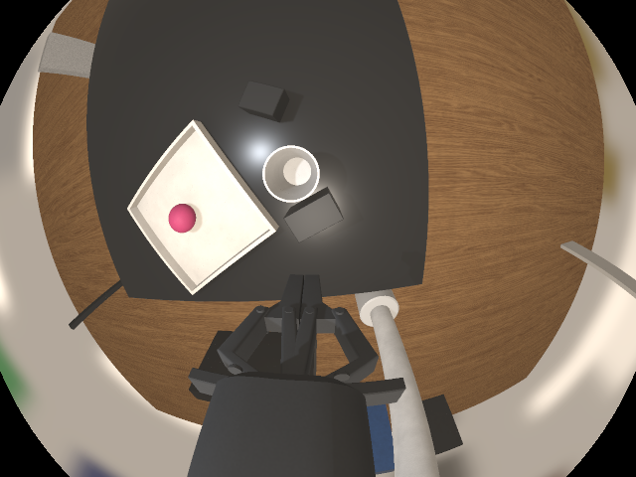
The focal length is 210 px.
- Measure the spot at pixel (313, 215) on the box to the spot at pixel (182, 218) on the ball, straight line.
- My estimate is 23.8 cm.
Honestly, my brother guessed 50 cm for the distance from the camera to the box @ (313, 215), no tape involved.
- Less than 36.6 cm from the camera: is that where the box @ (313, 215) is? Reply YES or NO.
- YES
